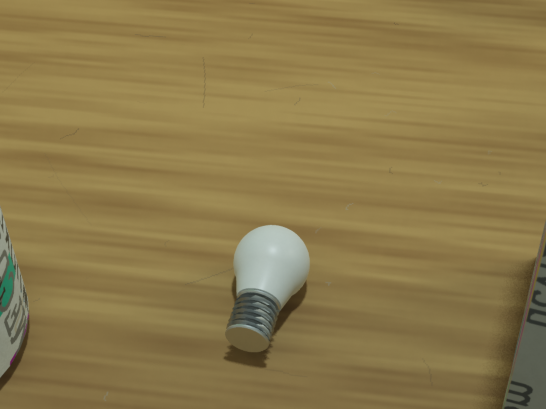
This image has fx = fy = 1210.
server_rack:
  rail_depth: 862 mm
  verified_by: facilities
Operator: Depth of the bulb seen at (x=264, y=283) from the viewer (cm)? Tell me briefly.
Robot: 36.1 cm, roughly.
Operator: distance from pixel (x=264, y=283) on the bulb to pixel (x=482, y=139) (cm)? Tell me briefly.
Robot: The distance is about 10.8 cm.
